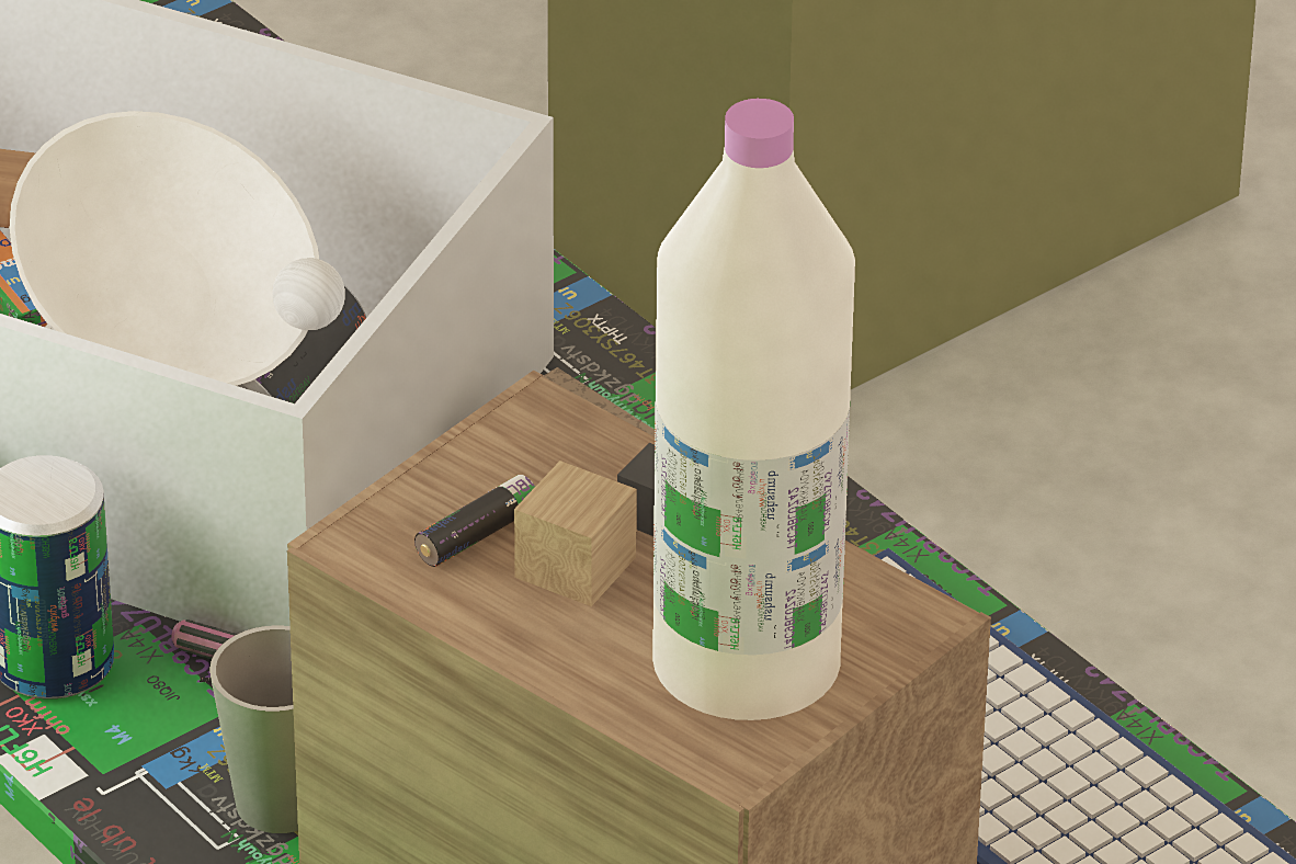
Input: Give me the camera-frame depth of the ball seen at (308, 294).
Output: Somewhere near 3.2 meters.
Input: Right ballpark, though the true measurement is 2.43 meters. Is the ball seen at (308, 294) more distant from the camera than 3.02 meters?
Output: No
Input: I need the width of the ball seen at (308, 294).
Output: 0.03 meters wide.
